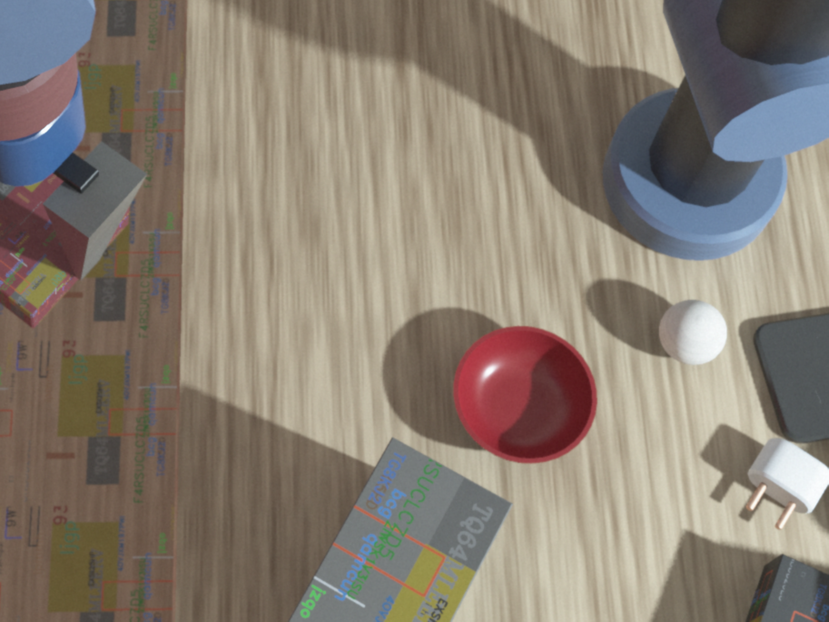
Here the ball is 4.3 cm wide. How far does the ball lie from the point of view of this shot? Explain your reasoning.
Physical size ≈ 4.3 cm (your figure)
Edges: (659, 332), (725, 332)
Size in the image = 725 − 659 = 66 px
Focal length ≈ 1480 px
Depth = focal length × physical size ÷ size in the image = 1480 × 4.3 ÷ 66 = 96.4 cm
